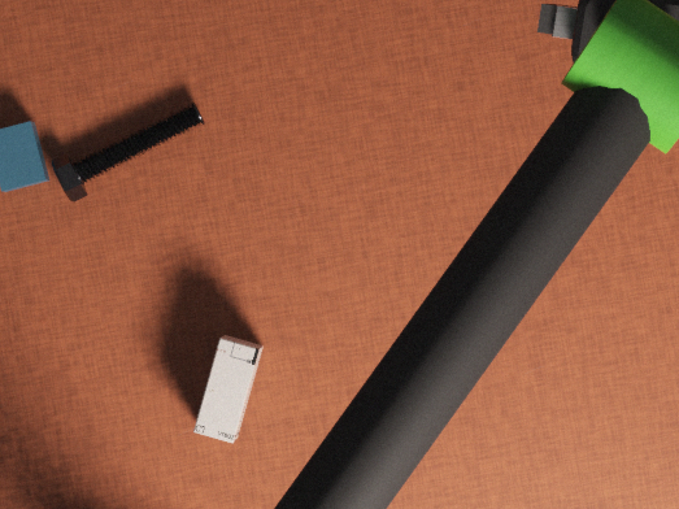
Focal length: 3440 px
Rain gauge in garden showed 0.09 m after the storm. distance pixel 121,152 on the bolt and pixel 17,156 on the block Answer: That's roughly 0.08 m.
